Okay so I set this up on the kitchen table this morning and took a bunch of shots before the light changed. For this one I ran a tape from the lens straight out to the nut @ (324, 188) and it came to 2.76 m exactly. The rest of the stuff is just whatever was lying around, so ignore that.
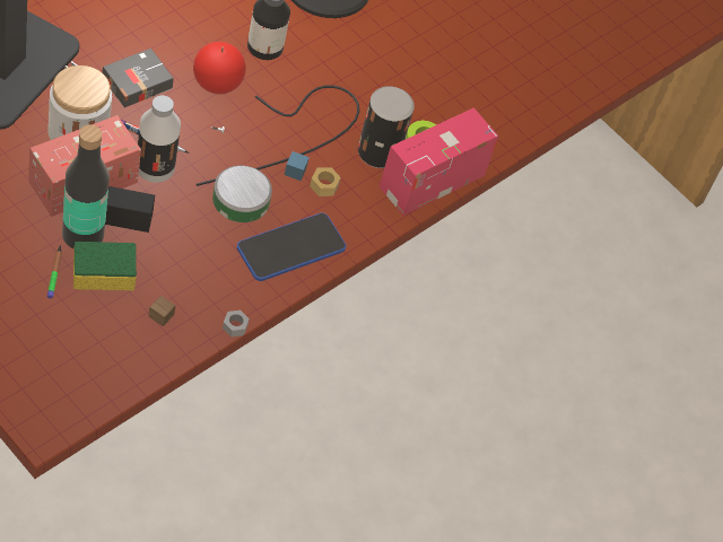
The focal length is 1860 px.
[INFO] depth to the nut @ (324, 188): 2.76 m.
